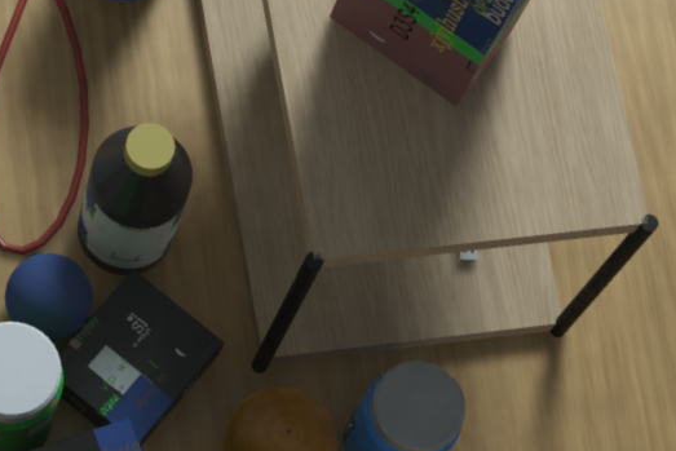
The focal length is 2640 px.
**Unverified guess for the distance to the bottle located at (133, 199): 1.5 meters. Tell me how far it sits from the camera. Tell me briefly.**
About 1.63 meters.

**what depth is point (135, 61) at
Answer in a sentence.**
Point (135, 61) sits about 1.8 meters away.

